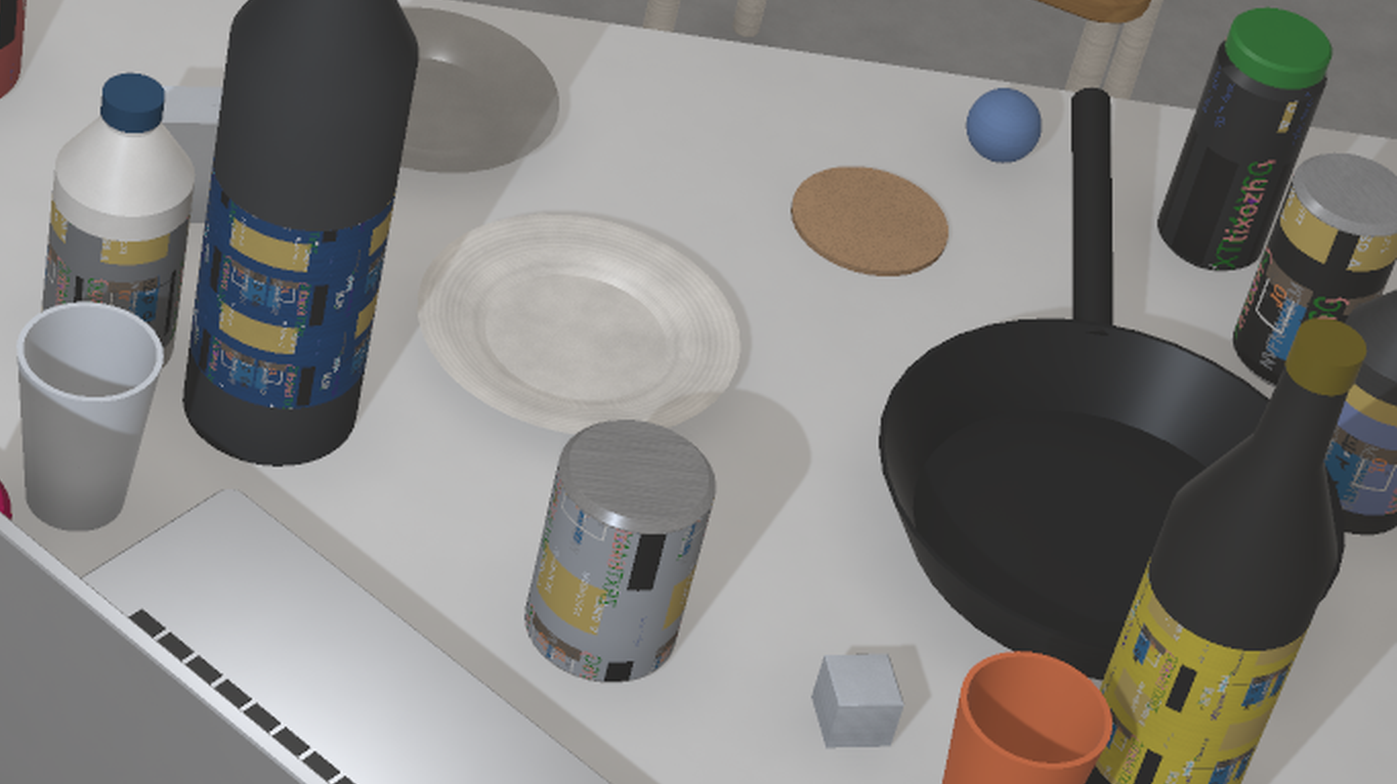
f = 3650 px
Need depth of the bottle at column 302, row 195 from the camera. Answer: 1.69 m
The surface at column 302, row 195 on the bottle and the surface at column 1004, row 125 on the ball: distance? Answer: 0.52 m
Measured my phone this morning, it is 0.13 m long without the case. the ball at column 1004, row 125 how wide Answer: 0.04 m
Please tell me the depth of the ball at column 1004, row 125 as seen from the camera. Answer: 2.05 m
